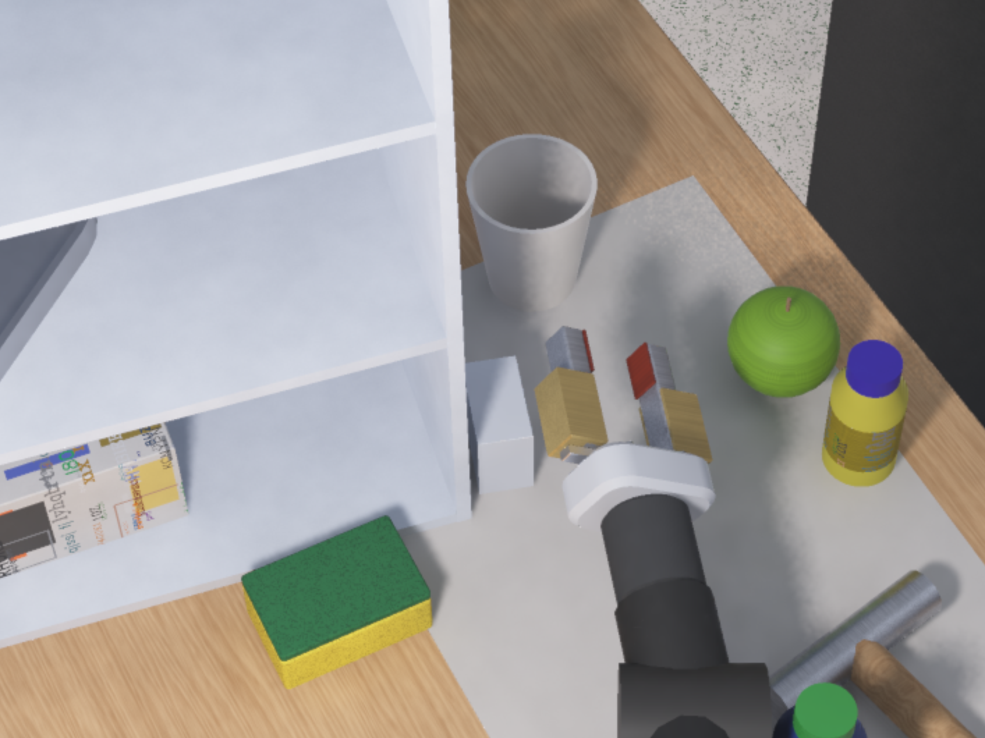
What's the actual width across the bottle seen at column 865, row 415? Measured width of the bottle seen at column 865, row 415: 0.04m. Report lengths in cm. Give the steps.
Physical size ≈ 4.0 cm (given)
No estimate is needed, so the answer is 4.0 cm.
